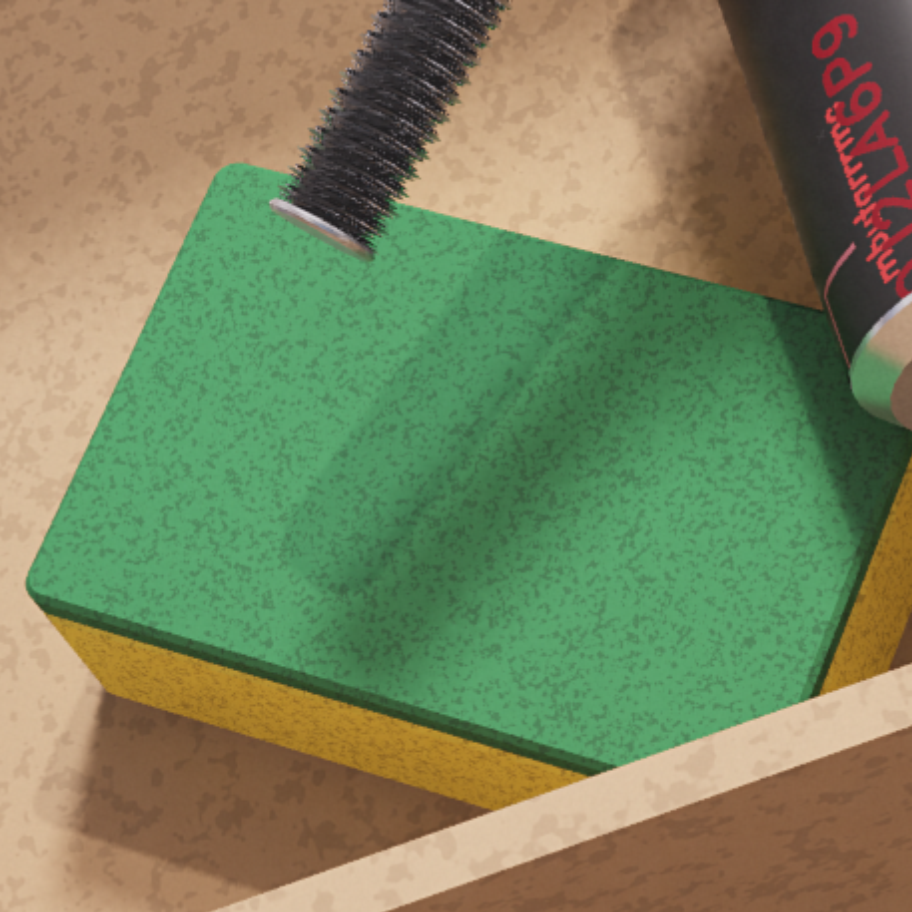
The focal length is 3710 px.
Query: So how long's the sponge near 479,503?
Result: 4.6 inches
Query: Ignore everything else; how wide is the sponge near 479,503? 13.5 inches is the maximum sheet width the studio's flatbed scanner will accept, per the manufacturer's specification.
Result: 3.1 inches
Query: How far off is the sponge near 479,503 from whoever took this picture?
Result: 20.2 inches
